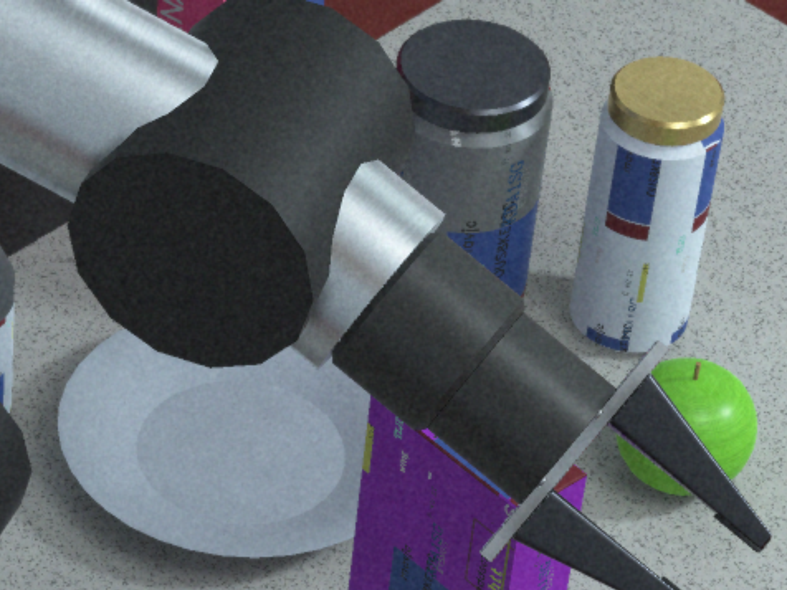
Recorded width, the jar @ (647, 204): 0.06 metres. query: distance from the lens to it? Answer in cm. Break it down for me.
Actual size = 6.0 cm (as stated)
Edges: (587, 193), (707, 216)
Apparent size = sqrt((707 - 587)^2 + (216 - 193)^2) = 122 px
Focal length ≈ 3900 px
Distance = focal length * actual size / apparent size = 3900 * 6.0 / 122 = 191.8 cm
